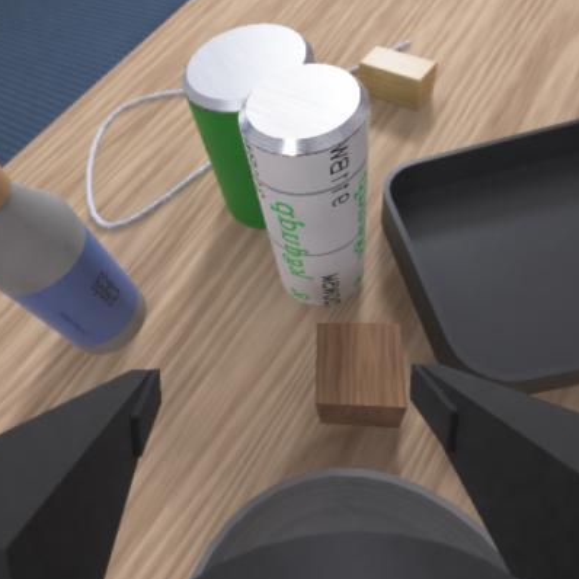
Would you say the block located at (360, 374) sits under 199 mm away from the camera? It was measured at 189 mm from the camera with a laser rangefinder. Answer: Yes
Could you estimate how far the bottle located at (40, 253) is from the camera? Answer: ~173 mm
